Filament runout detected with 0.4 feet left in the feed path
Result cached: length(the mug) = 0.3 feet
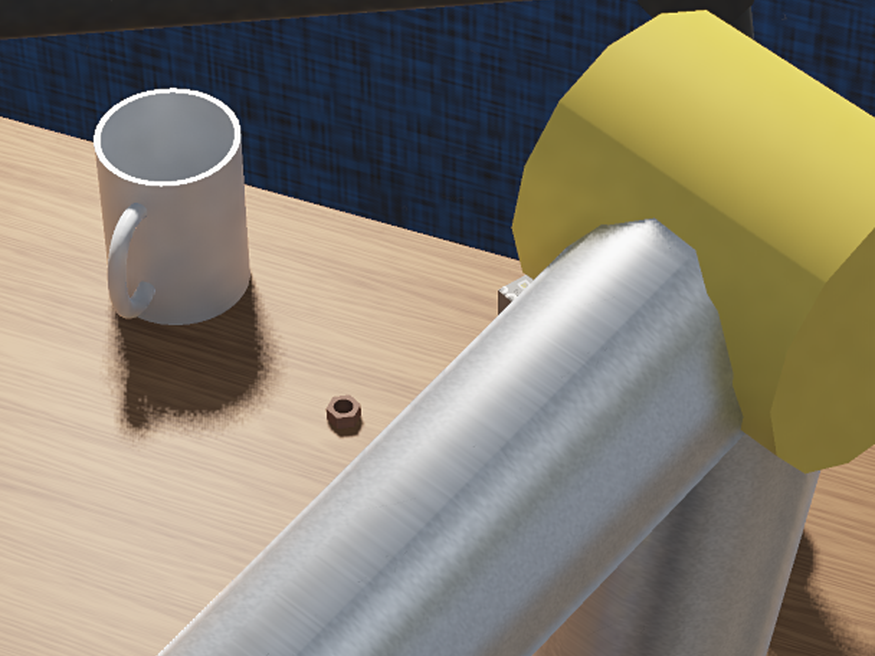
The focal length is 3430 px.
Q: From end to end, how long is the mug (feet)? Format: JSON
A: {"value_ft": 0.3}
